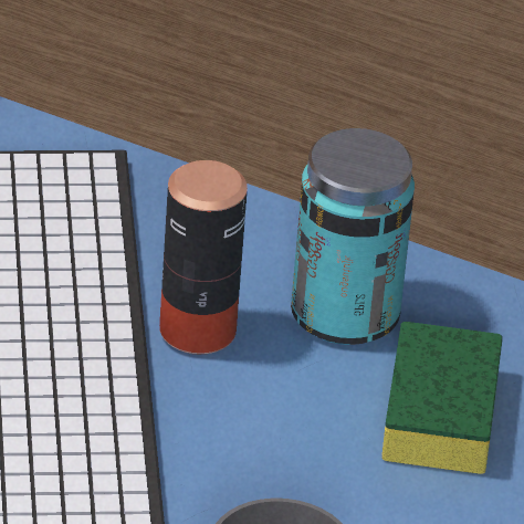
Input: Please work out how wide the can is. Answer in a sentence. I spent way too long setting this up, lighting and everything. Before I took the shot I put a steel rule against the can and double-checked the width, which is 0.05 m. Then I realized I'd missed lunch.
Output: The width across the can works out to 0.05 m.
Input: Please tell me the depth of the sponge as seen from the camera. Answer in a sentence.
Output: Along the camera's viewing axis, the sponge is 2.4 m out.
